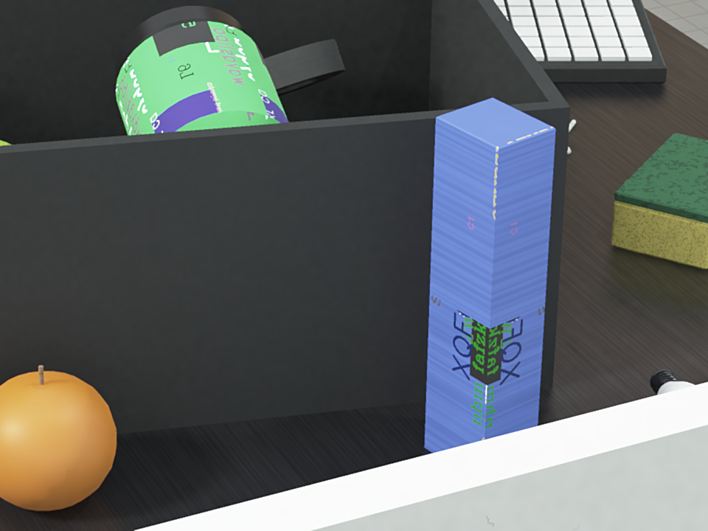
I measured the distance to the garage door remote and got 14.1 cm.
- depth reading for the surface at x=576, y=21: 173.9 cm
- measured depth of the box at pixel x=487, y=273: 117.7 cm
